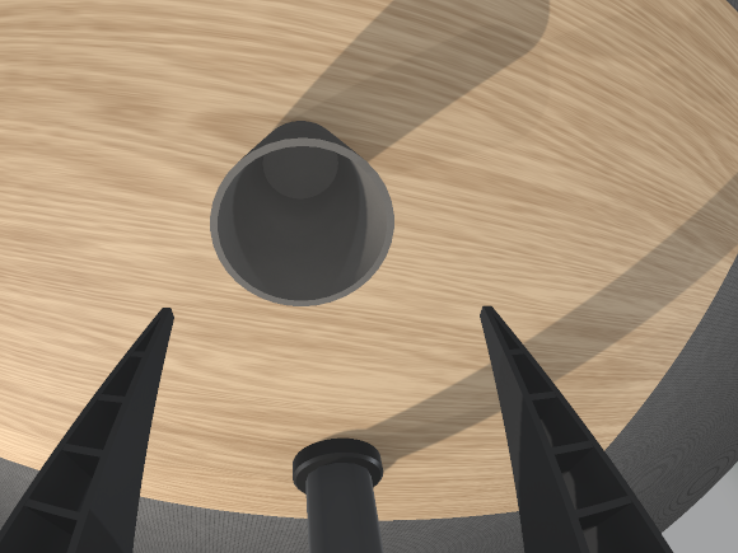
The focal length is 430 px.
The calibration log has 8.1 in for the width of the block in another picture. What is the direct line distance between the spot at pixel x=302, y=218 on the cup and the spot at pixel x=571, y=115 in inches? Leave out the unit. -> 7.6
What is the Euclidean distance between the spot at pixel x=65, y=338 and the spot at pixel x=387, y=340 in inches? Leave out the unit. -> 10.3
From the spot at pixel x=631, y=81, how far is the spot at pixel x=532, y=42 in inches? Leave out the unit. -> 3.5
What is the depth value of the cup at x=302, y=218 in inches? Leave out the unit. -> 9.2
